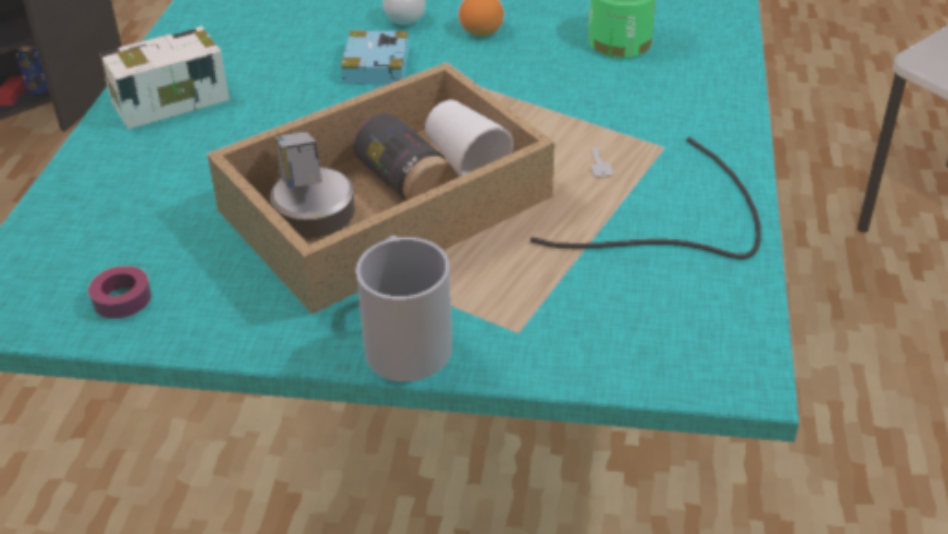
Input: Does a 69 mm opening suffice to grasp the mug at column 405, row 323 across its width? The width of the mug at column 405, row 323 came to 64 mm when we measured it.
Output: Yes
